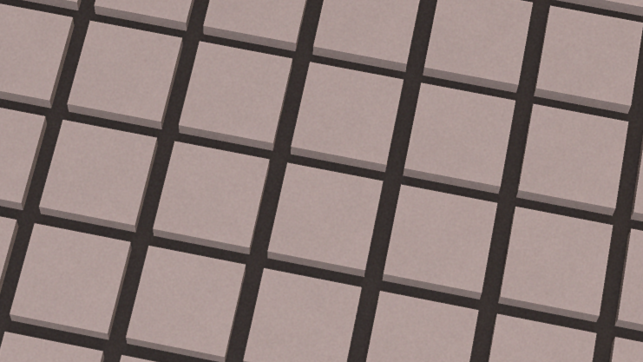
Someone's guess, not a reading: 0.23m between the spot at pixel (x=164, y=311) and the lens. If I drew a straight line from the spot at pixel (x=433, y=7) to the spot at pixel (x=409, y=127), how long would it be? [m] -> around 0.023m
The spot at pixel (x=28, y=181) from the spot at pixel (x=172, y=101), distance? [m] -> around 0.028m
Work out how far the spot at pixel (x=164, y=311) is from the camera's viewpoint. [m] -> around 0.316m
